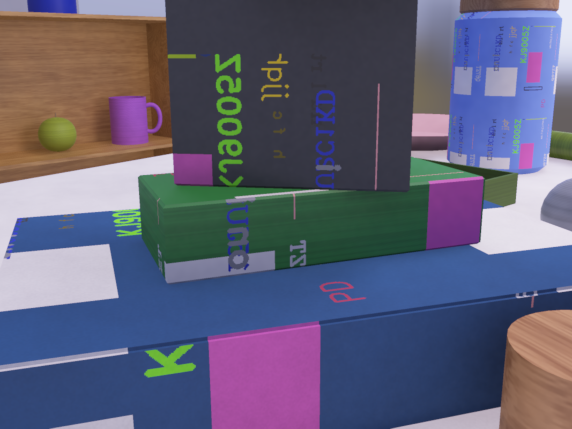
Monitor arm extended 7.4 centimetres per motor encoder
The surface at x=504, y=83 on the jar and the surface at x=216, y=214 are 38.5 centimetres apart.
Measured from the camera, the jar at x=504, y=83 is 50.4 centimetres away.
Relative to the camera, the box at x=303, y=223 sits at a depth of 19.8 centimetres.
